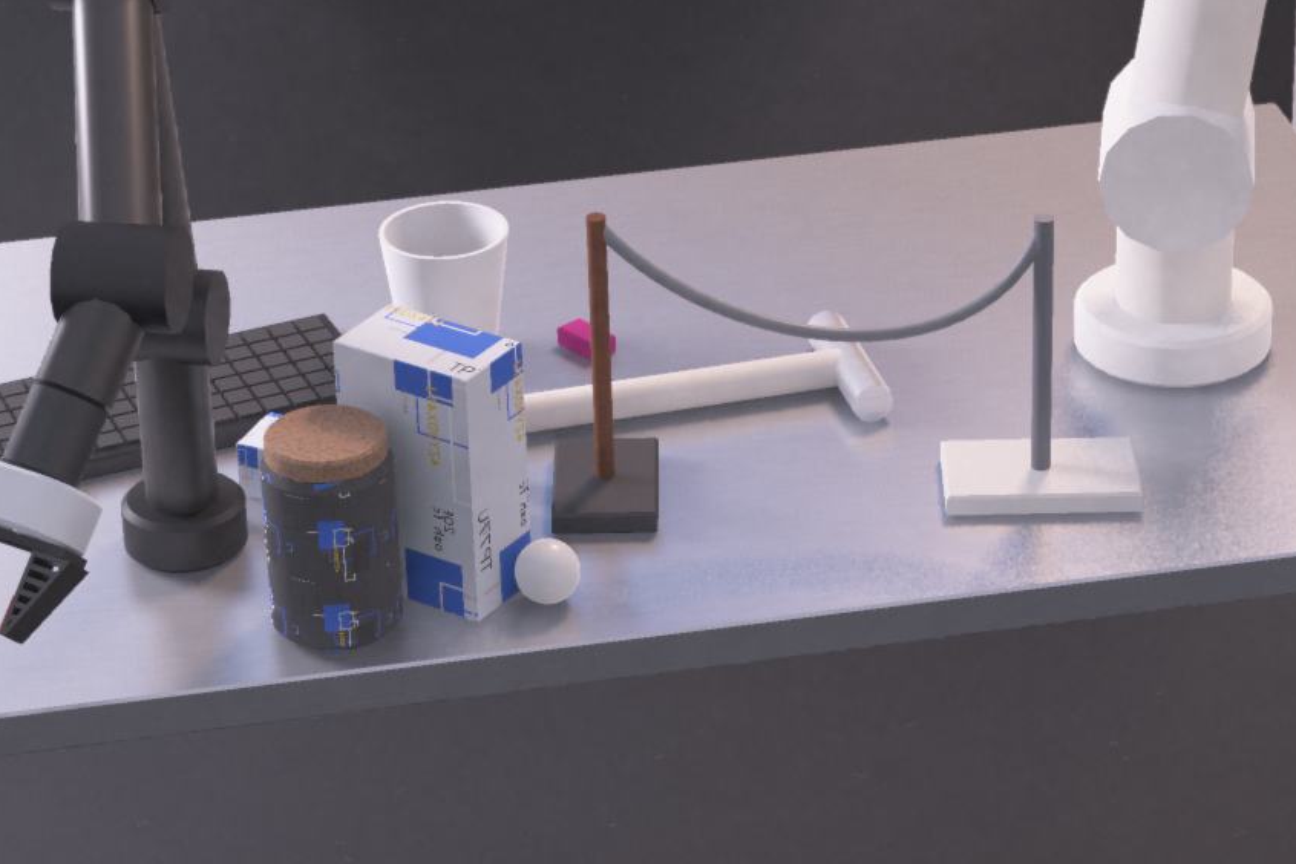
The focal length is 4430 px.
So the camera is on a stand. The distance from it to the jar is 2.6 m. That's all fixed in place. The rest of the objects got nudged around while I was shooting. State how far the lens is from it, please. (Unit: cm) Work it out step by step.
Distance = 260.0 cm (your figure)
So the depth is 260.0 cm.
